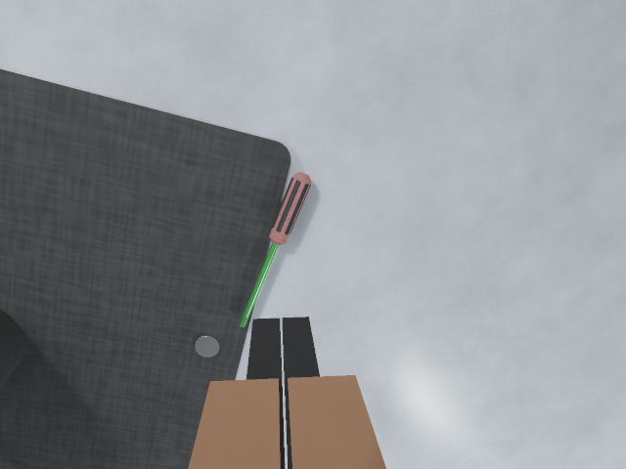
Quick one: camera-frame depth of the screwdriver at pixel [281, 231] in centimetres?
about 24.2 centimeters
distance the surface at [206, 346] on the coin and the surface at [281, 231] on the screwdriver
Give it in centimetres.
about 11.5 centimeters
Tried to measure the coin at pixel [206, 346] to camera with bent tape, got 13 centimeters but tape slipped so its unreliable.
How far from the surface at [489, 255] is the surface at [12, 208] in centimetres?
about 34.5 centimeters
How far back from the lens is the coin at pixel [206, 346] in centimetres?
about 27.6 centimeters
